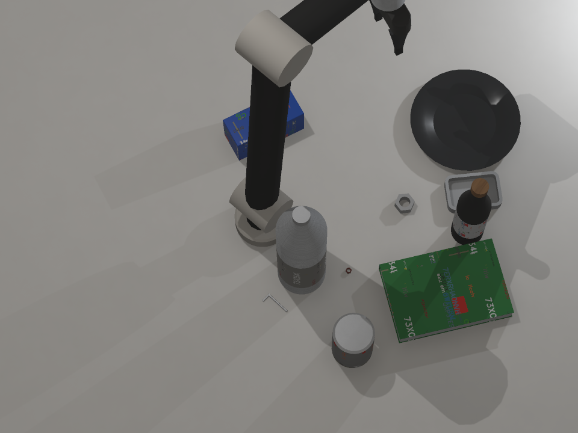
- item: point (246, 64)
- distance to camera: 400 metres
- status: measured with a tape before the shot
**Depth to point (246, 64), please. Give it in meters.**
That 400 metres doesn't fit this picture. I'd estimate 3.01 metres.

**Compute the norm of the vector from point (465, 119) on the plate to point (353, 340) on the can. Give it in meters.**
0.52 metres.

